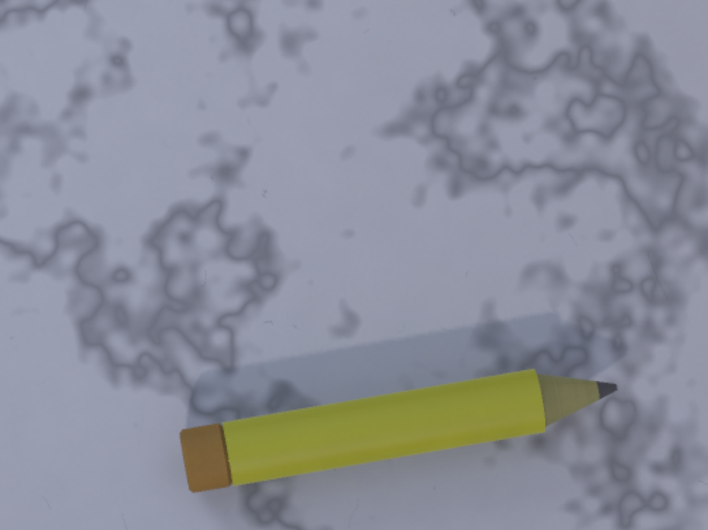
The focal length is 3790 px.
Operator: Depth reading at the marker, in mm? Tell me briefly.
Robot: 1010 mm, roughly.
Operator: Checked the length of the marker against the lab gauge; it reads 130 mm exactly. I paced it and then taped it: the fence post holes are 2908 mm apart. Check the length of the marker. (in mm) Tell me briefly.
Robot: Using the given value, 130 mm.
